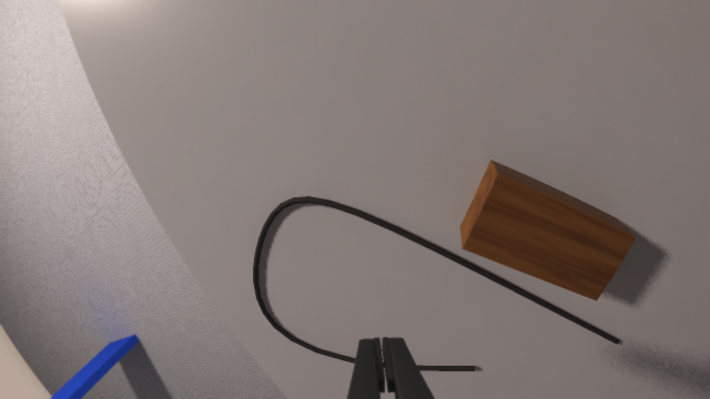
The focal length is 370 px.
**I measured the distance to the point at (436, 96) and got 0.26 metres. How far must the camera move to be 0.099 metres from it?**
0.161 metres

